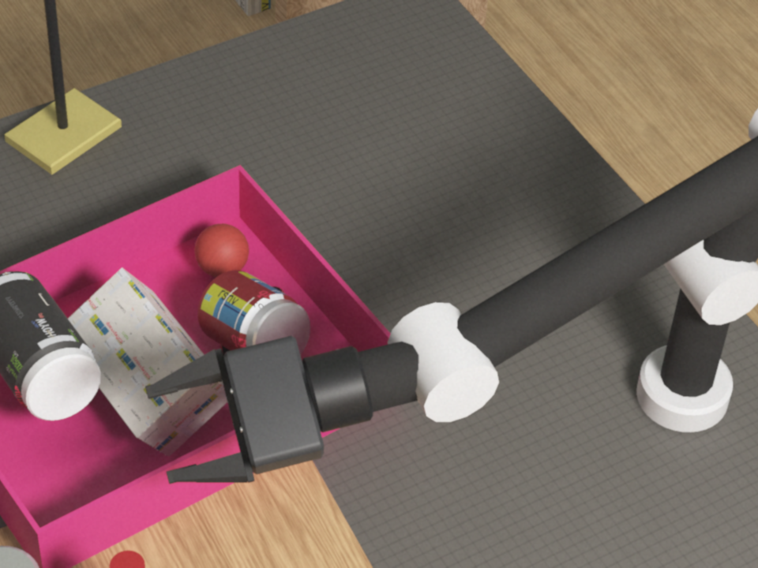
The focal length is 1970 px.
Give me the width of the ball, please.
About 0.05 meters.
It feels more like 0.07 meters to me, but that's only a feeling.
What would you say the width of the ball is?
About 0.05 meters.
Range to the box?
About 1.88 meters.
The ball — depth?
About 2.02 meters.
